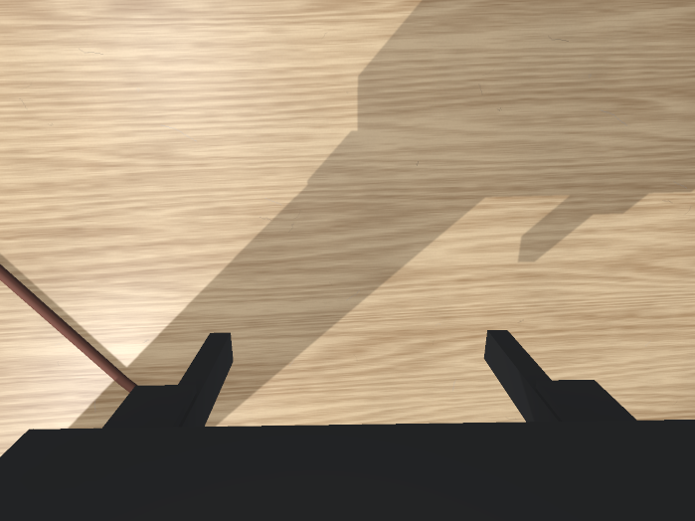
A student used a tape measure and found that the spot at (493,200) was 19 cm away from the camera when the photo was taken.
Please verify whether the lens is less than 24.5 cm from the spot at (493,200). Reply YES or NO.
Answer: YES
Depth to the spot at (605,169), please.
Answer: approximately 18.9 cm
